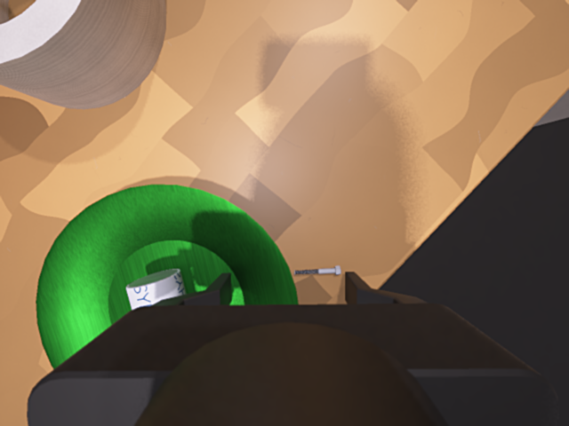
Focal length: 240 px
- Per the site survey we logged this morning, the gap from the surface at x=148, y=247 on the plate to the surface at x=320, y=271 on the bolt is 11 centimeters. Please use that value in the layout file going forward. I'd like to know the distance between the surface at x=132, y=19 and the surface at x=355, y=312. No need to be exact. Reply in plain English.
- From the surface at x=132, y=19 to the surface at x=355, y=312 it is 17 centimeters.
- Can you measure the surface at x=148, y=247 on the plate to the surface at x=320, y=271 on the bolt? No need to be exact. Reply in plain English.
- Going straight from the surface at x=148, y=247 on the plate to the surface at x=320, y=271 on the bolt covers 11 centimeters.
